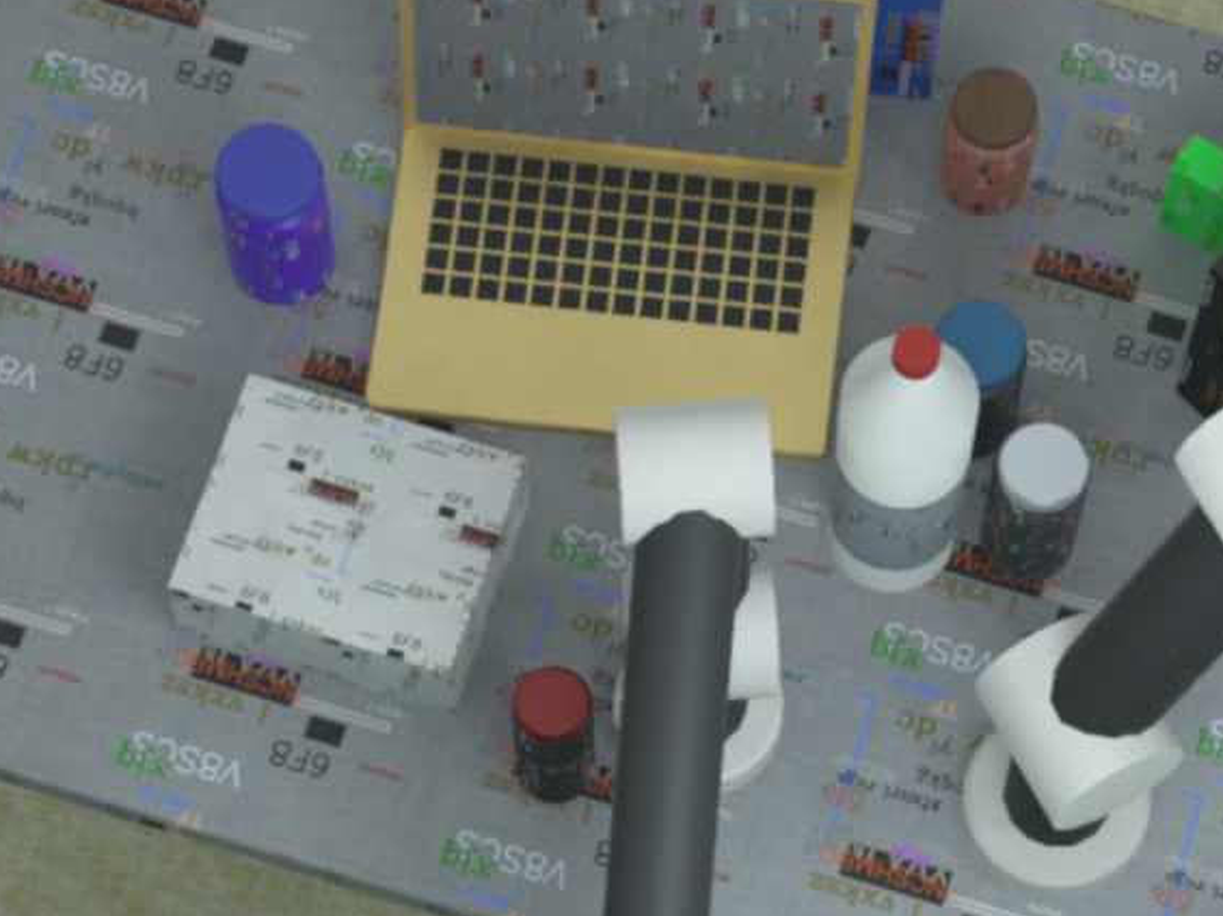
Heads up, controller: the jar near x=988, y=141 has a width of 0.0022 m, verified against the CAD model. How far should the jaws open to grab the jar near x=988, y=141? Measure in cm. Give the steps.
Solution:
0.0022 m can't be right, so I'll go by the picture.
Distance: about 310.1 cm
Edges: (944, 133), (1031, 148)
Apparent size = sqrt((1031 - 944)^2 + (148 - 133)^2) = 88 px
Focal length: about 4570 px
Physical size = distance * apparent size / focal length = 310.1 * 88 / 4570 = 6.0 cm
